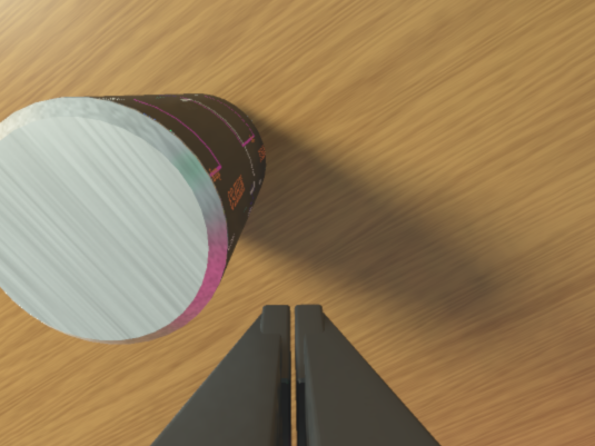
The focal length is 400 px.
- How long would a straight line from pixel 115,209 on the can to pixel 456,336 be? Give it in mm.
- approx 218 mm
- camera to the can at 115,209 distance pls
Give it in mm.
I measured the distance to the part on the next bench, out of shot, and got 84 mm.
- The depth is 96 mm.
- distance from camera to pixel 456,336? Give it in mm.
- 246 mm.
